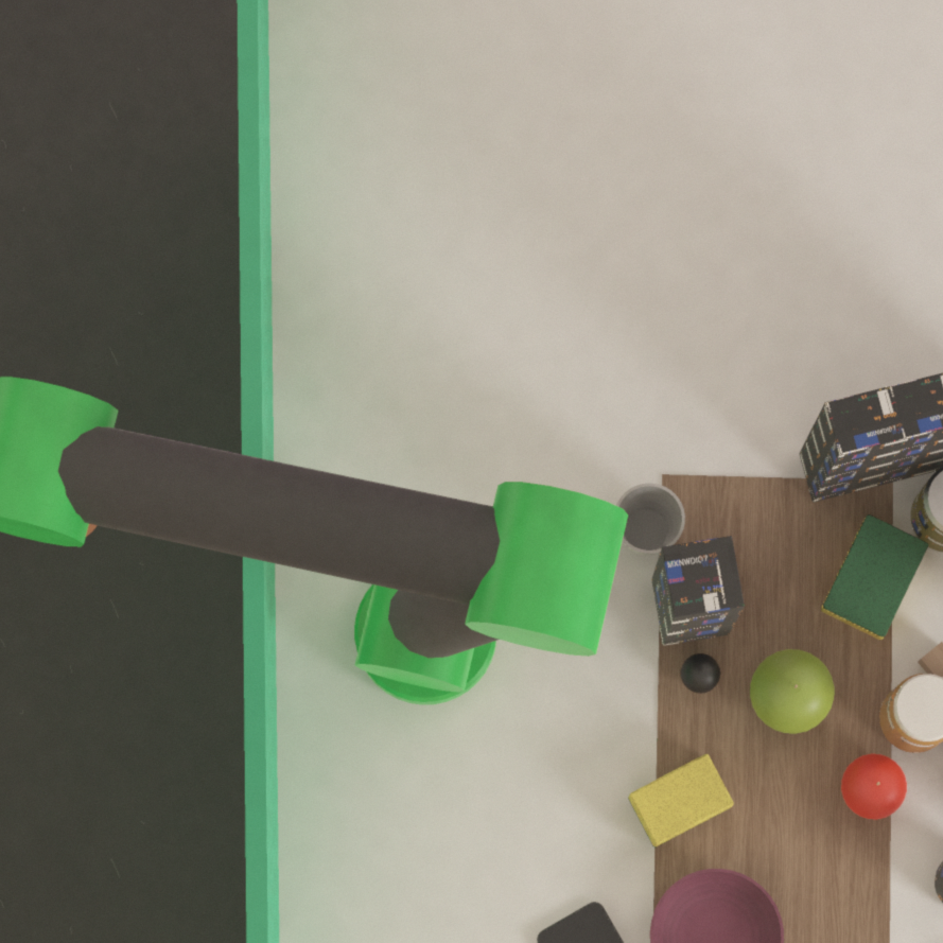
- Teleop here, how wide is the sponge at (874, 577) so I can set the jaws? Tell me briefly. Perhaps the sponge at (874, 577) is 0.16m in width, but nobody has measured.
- 0.07m wide.
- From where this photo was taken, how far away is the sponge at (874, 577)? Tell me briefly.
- 3.19m.
